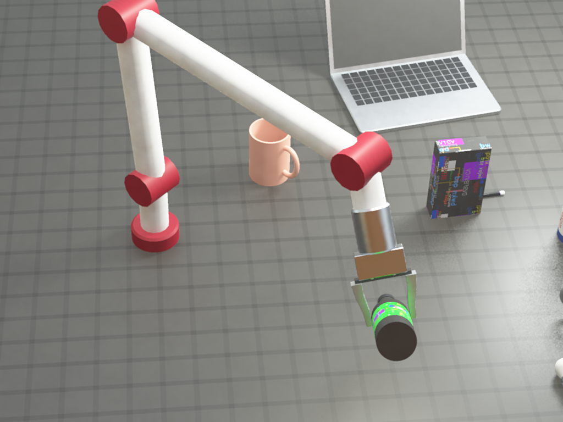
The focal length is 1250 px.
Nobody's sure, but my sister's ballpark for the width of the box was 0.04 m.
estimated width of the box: 0.1 m.
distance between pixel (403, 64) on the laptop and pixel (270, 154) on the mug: 0.48 m.
